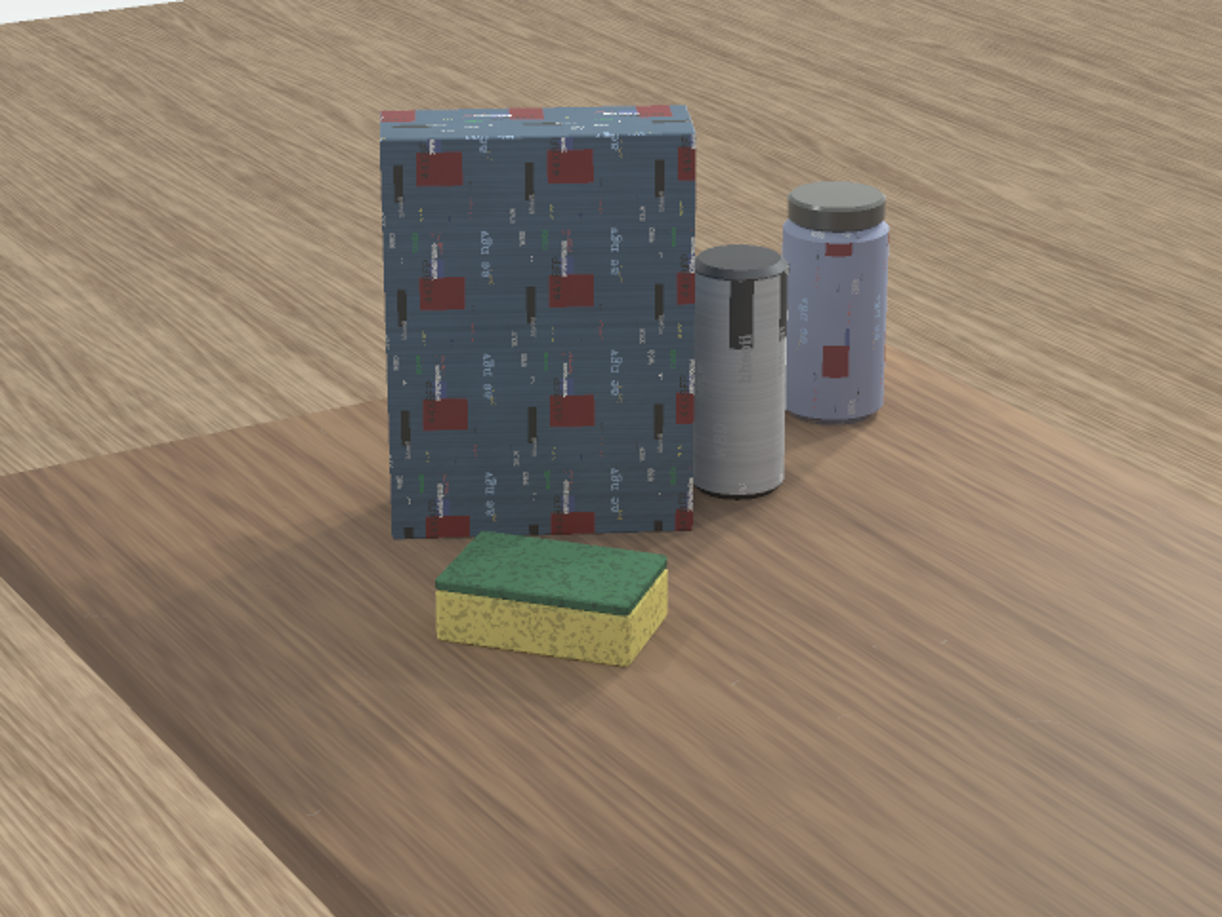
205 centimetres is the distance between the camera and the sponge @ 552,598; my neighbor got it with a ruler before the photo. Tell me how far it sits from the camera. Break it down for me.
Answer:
Distance ≈ 205.0 cm (your figure)
So the depth is 205.0 cm.
